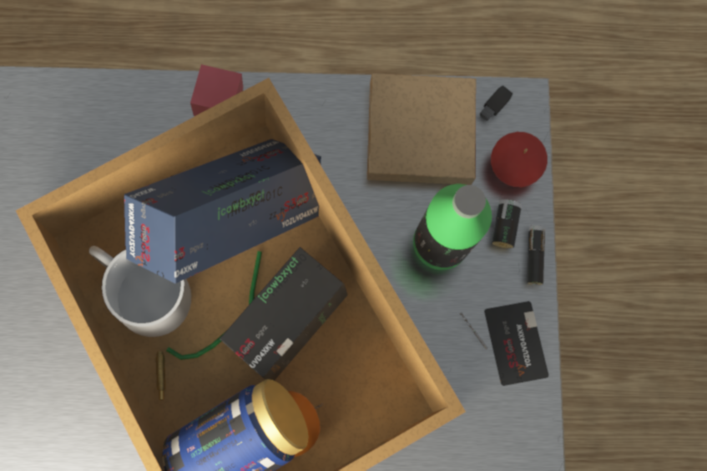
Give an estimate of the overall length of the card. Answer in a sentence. Along its longest axis, the card measures 0.08 metres.
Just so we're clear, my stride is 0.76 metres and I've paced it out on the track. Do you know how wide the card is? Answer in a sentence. The physical width of the card comes out to 0.05 metres.
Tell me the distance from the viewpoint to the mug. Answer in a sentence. Relative to the camera, the mug sits at a depth of 1.24 metres.
